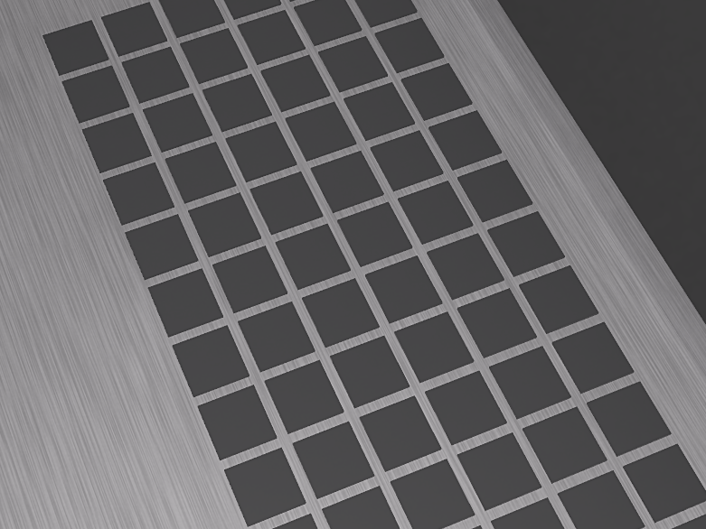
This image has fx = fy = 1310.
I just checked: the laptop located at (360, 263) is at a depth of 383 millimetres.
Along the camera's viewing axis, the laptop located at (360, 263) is 383 millimetres out.
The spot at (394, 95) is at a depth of 413 millimetres.
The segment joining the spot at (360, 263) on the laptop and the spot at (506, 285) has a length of 43 millimetres.
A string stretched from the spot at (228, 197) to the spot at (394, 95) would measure 64 millimetres.
